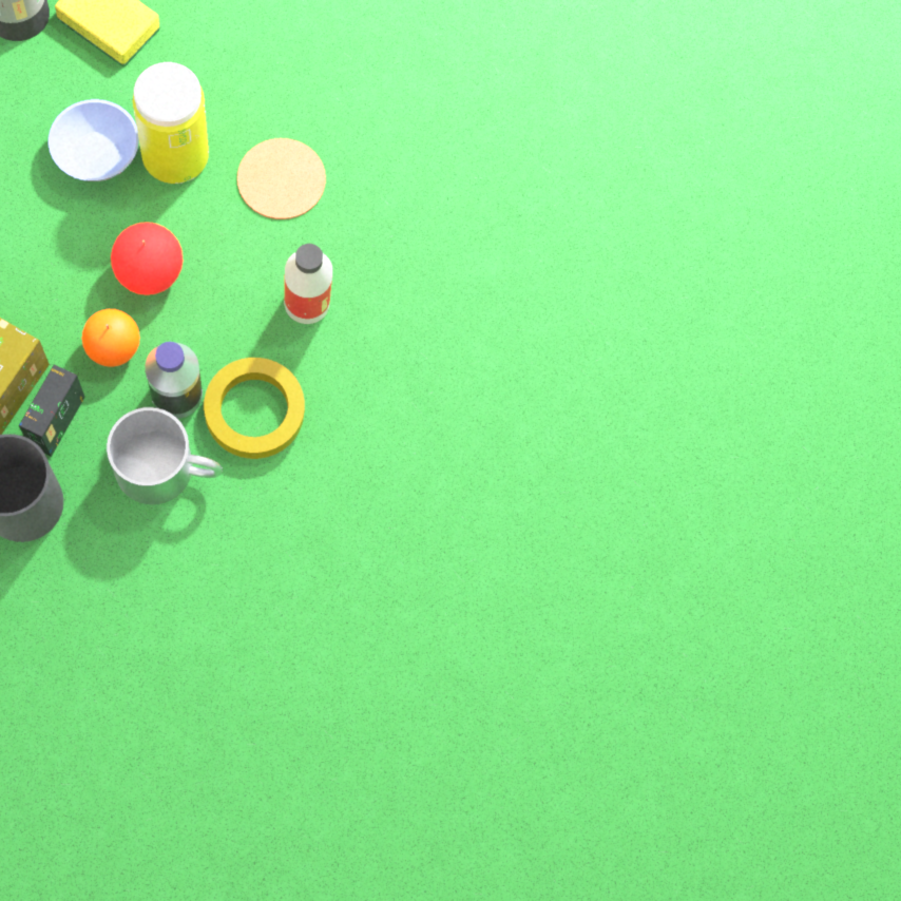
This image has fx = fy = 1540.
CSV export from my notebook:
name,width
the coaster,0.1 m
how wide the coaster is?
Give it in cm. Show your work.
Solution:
Real size: about 10.0 cm (given)
So the width is 10.0 cm.
